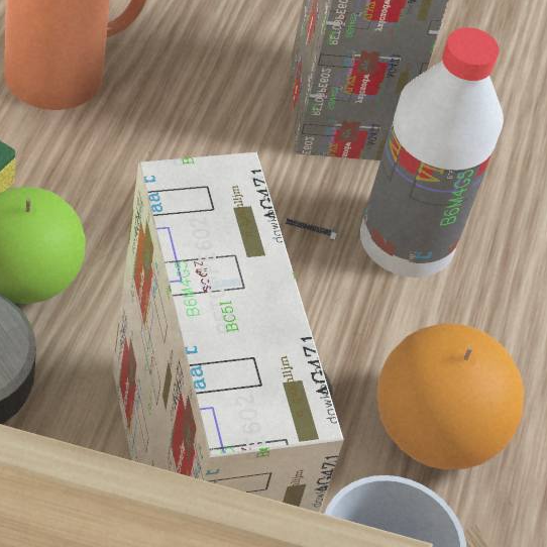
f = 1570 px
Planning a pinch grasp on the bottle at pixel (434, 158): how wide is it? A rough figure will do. Around 6 cm
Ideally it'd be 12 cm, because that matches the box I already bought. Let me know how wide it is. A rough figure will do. Around 6 cm
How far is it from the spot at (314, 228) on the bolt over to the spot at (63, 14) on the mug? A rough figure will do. Around 21 cm
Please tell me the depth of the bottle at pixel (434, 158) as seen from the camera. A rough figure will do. Around 92 cm
